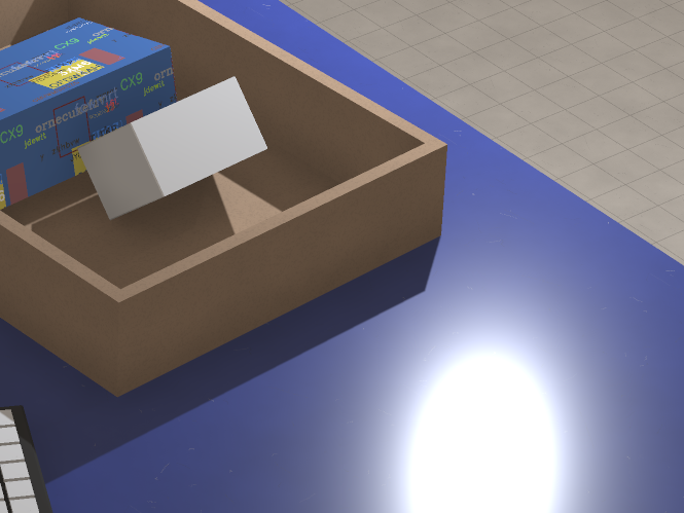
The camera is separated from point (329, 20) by 4.49 metres.
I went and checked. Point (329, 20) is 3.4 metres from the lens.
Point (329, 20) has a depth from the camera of 3.4 metres.
